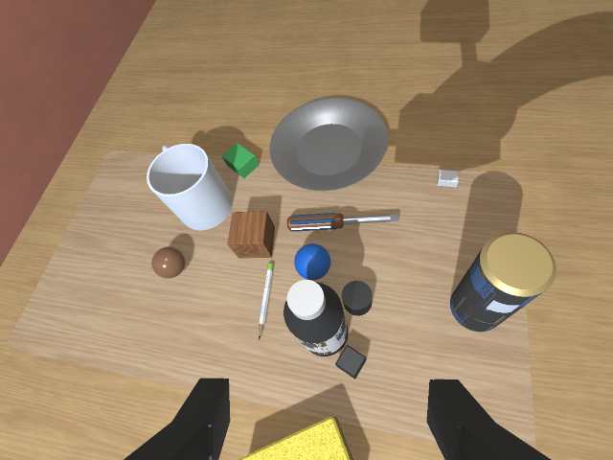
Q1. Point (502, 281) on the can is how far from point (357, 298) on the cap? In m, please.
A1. Roughly 0.155m.

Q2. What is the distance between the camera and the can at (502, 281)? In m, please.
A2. Roughly 0.269m.

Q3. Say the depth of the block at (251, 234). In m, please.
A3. Roughly 0.427m.

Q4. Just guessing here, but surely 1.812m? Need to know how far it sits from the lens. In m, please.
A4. Roughly 0.427m.

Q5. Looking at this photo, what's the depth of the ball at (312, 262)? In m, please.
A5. Roughly 0.402m.

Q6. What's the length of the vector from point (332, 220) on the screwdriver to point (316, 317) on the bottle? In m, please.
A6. Roughly 0.171m.

